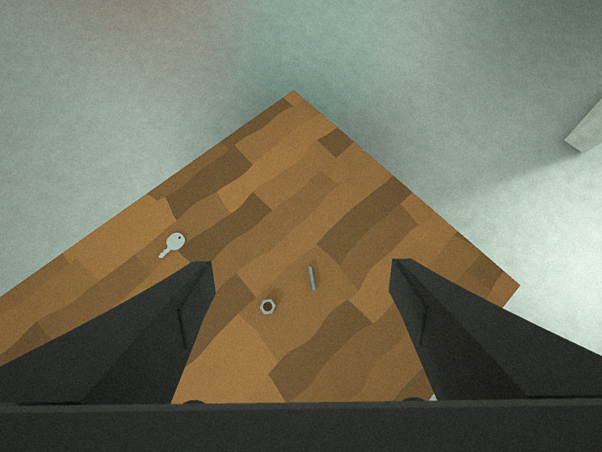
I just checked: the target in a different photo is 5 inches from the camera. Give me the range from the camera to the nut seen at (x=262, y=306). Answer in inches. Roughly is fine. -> 15 inches
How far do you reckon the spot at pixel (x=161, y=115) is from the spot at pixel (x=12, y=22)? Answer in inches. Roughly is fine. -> 45 inches
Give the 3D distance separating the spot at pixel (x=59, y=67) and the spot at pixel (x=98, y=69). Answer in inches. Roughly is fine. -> 8 inches
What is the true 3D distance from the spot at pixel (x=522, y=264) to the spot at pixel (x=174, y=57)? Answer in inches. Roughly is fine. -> 77 inches
